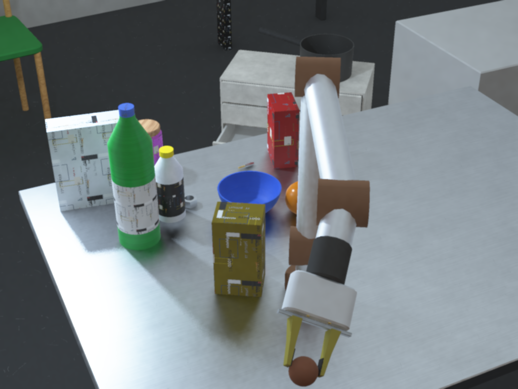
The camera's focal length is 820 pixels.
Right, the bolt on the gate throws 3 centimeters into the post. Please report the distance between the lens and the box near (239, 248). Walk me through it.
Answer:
Real size ≈ 9.7 cm
Edges: (212, 249), (264, 249)
Size in the image = 264 - 212 = 52 px
Depth = focal length × real size / size in the image = 820 × 9.7 / 52 = 153.0 cm
